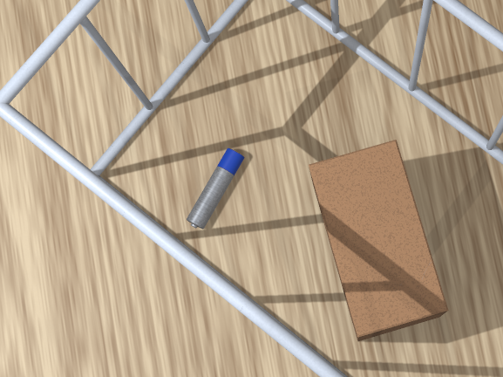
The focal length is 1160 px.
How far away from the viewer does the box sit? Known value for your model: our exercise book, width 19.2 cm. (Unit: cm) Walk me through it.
Physical size ≈ 4.4 cm
Endpoints: (333, 253), (422, 227)
Apparent size = √((422 − 333)² + (253 − 227)²) = 93 px
Depth = focal length × physical size ÷ apparent size = 1160 × 4.4 ÷ 93 = 54.9 cm
